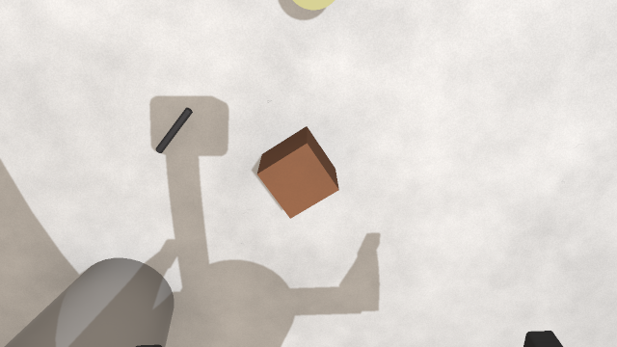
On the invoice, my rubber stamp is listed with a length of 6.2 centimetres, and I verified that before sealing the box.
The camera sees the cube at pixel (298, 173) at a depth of 23.3 centimetres.
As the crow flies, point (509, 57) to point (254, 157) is 14.8 centimetres.
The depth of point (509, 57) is 24.2 centimetres.
